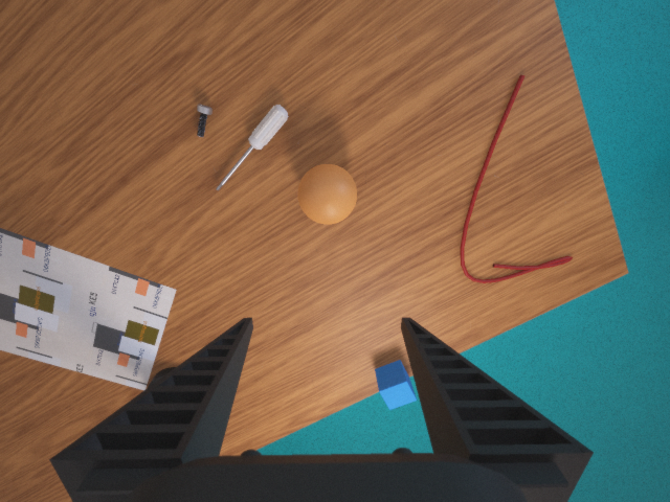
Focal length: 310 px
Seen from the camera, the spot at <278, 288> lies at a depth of 43.6 cm.
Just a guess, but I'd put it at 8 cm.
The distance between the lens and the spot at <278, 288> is 43.6 cm.
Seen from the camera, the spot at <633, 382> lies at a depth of 150.4 cm.
